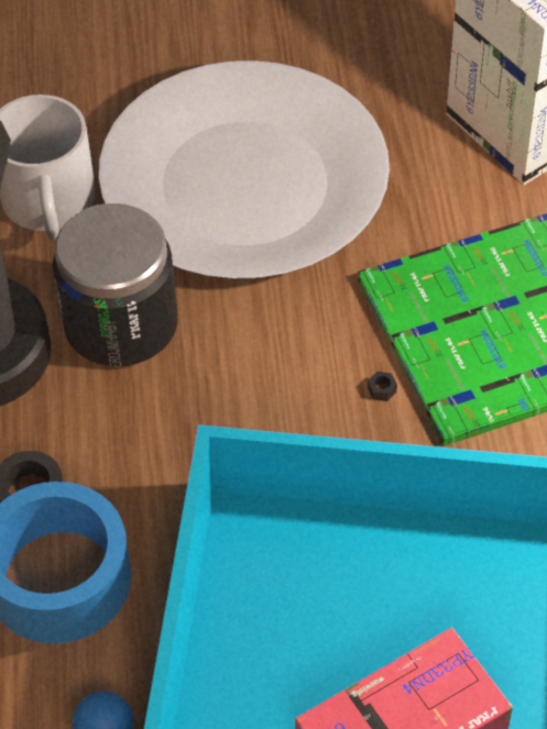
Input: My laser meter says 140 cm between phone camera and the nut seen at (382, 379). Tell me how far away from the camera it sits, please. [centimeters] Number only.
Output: 140
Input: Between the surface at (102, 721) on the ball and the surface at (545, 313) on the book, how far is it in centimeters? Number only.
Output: 47
